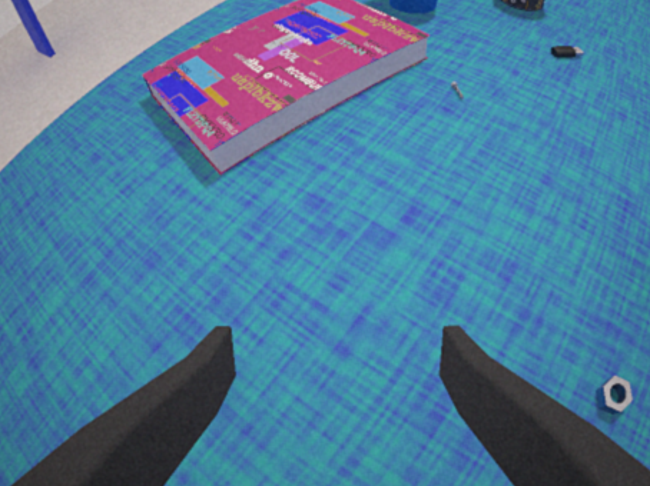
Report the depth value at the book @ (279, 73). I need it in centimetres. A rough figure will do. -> Estimated at 33 centimeters.
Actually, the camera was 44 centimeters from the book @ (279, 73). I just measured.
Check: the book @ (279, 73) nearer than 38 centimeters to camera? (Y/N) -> N
